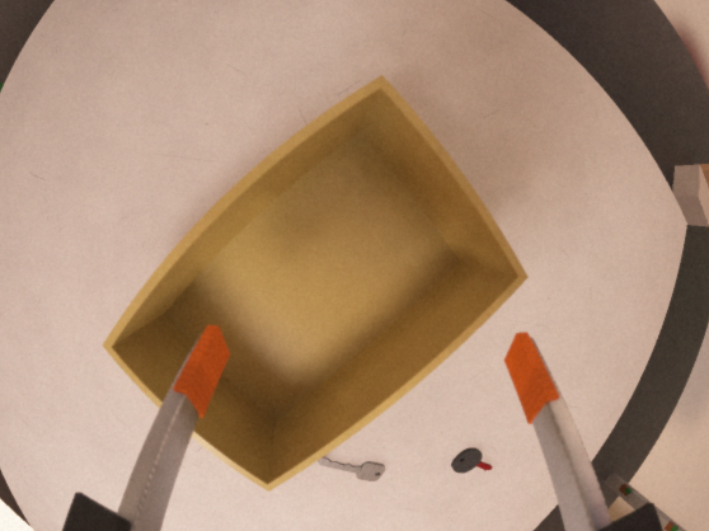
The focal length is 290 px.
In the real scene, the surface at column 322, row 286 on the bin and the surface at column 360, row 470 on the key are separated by 14.3 cm, point to point.
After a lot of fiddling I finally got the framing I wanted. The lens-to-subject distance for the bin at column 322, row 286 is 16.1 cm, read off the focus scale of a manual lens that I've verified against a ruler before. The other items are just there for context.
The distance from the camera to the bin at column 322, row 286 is 16.1 cm.
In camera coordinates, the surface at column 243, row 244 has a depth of 15.3 cm.
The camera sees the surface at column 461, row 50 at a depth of 15.6 cm.
